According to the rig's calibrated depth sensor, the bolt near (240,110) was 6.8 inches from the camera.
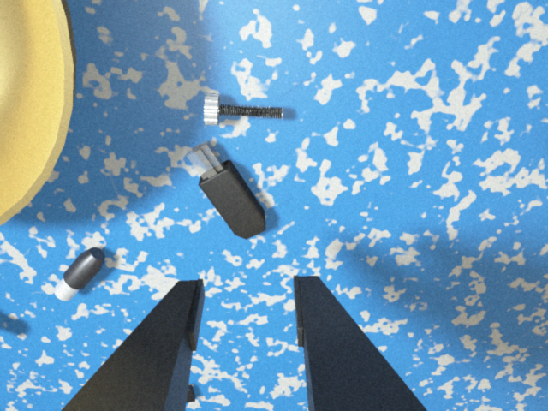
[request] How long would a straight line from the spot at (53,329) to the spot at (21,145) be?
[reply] 4.1 inches.
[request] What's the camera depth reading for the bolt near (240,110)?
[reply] 6.8 inches.
